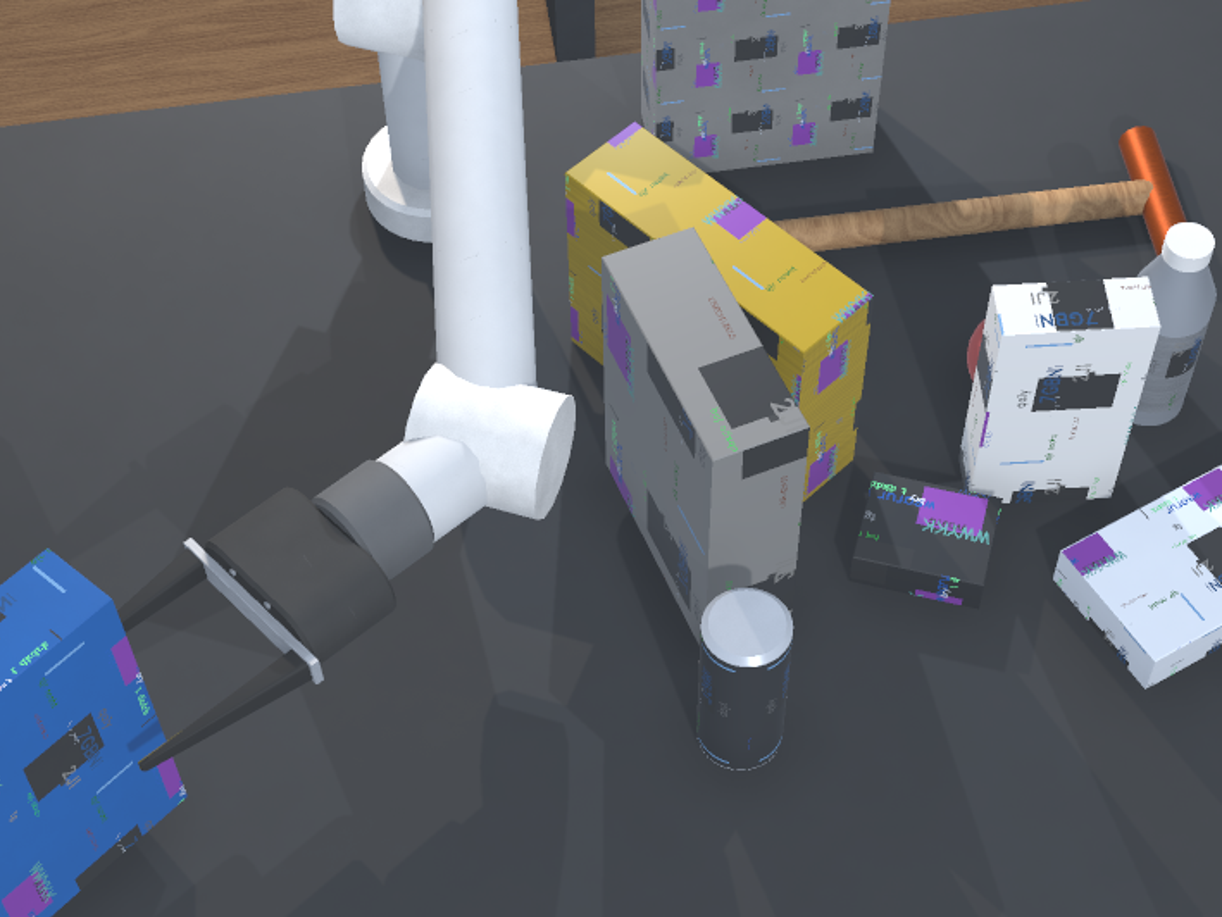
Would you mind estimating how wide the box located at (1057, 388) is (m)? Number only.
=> 0.1
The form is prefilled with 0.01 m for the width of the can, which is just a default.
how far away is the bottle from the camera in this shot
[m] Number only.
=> 1.48
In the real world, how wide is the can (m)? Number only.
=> 0.05
